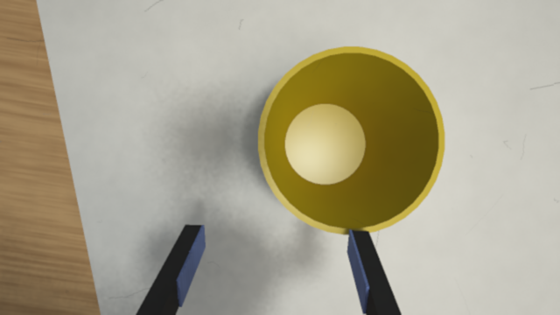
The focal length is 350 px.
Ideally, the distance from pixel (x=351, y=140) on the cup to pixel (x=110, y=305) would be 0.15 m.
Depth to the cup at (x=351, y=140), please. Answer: ~0.245 m
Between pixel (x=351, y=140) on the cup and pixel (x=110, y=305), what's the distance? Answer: ~0.207 m
